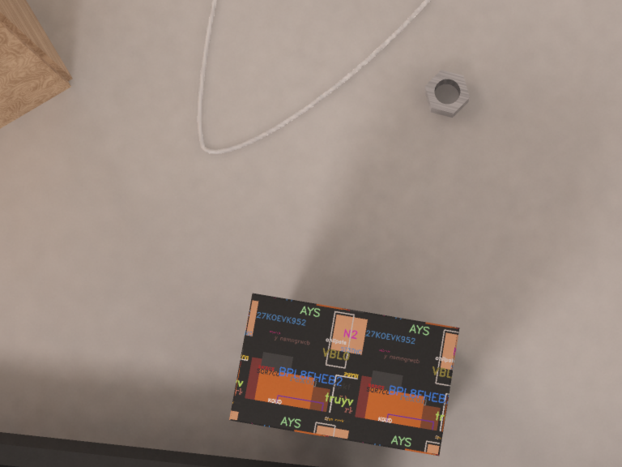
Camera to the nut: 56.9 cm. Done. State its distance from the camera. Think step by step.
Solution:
Distance = 56.9 cm (as stated)
So the depth is 56.9 cm.
